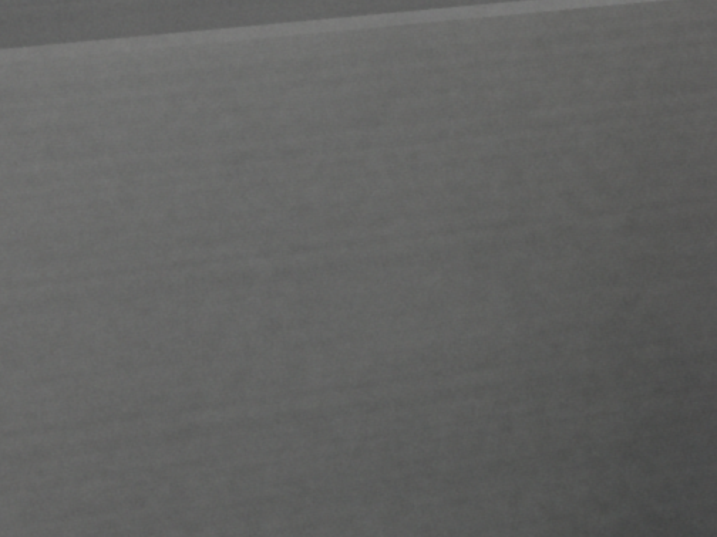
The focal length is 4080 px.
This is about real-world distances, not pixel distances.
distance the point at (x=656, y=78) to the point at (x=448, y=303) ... 5 centimetres
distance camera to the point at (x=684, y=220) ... 60 centimetres
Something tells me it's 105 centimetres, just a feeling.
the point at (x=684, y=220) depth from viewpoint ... 60 centimetres
